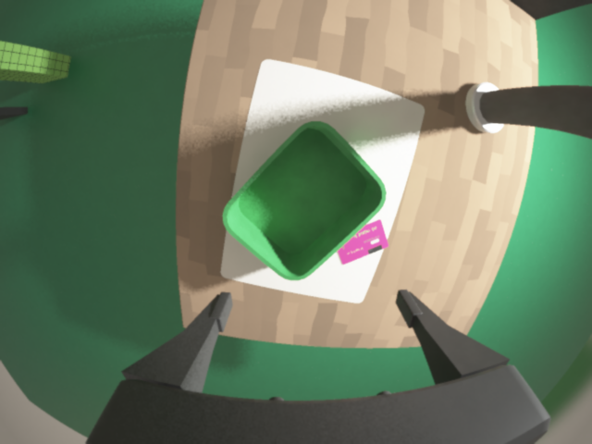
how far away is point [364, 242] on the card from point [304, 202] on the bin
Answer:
123 millimetres.
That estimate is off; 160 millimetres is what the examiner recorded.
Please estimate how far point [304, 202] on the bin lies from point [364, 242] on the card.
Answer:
160 millimetres.
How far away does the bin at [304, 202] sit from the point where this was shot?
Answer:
513 millimetres.
